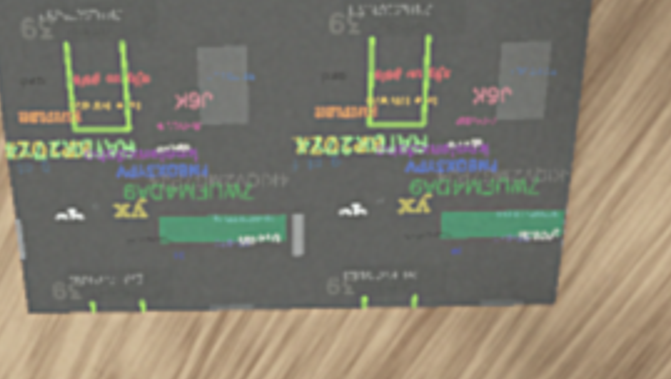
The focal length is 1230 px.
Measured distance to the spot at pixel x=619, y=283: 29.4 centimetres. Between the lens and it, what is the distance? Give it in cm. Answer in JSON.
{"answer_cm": 29.4}
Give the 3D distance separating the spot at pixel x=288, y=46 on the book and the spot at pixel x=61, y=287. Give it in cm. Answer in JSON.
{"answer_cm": 7.7}
